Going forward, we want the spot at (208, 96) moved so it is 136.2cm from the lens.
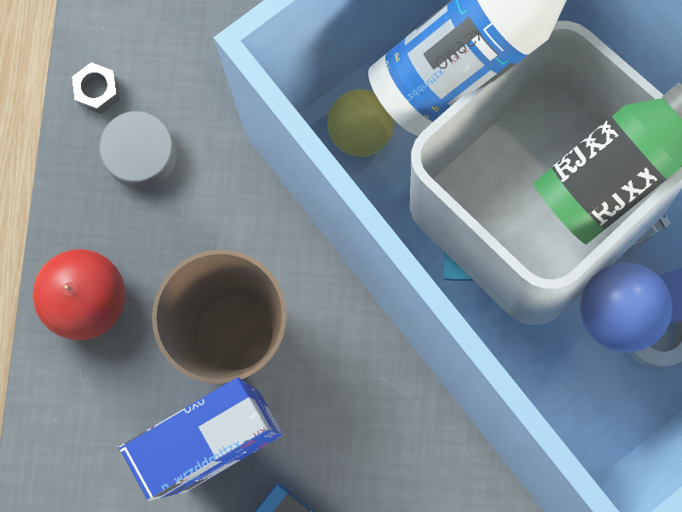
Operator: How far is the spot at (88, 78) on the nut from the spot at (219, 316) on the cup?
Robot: 21.4cm
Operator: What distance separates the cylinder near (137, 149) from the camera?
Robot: 88cm
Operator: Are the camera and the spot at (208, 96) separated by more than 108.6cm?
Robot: No
